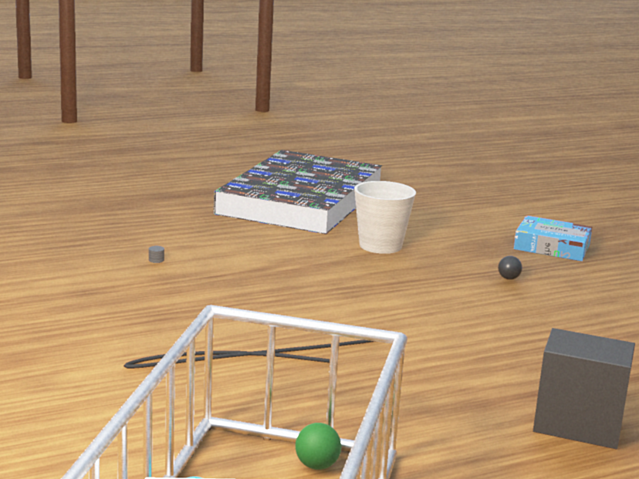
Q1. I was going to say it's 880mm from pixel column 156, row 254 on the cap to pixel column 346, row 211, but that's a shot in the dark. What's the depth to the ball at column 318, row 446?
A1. around 930mm

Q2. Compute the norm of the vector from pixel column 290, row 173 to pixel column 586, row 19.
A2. around 2223mm

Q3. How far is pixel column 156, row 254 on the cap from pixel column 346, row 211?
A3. around 330mm

